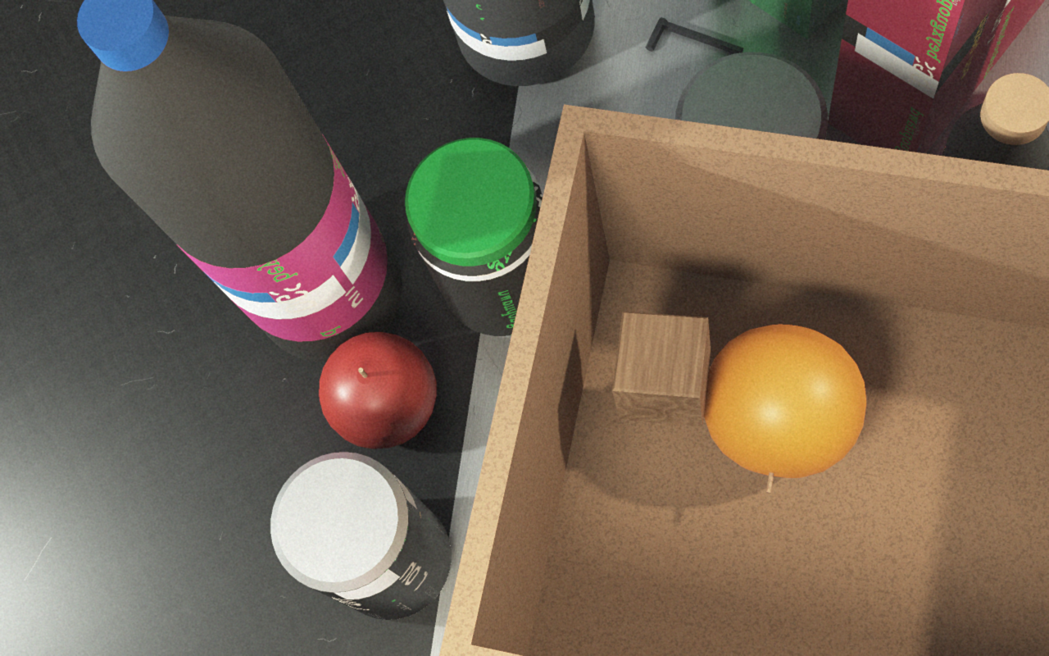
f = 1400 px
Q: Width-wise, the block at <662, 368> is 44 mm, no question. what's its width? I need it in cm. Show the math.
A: Real size: about 4.4 cm, as given
There's nothing to calculate: the width is 4.4 cm.
